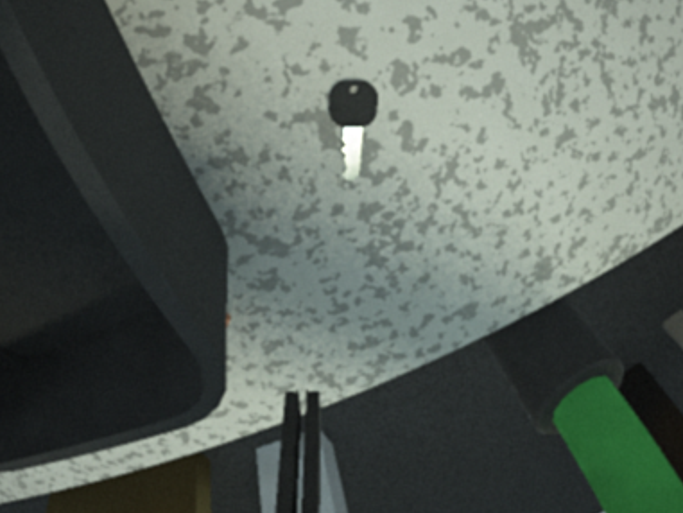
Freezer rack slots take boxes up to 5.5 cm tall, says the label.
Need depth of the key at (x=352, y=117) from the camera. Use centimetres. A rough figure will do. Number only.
18
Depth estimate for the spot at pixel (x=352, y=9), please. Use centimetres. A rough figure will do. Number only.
16
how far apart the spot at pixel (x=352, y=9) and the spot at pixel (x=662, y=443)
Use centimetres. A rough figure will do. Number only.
213
